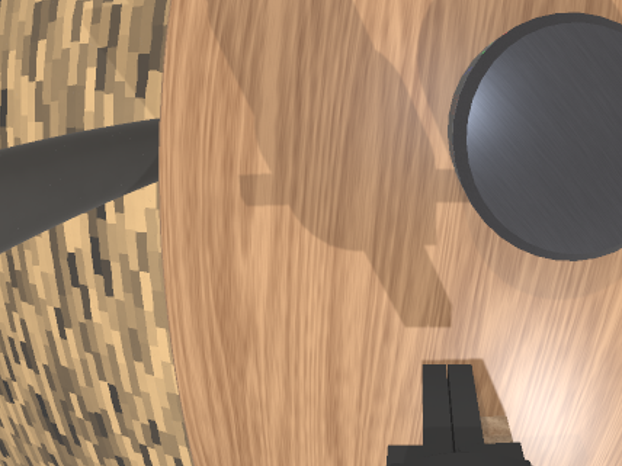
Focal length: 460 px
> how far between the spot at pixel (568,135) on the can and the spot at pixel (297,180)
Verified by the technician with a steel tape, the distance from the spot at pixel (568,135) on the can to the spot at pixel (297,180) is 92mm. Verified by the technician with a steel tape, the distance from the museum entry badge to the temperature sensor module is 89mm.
92mm
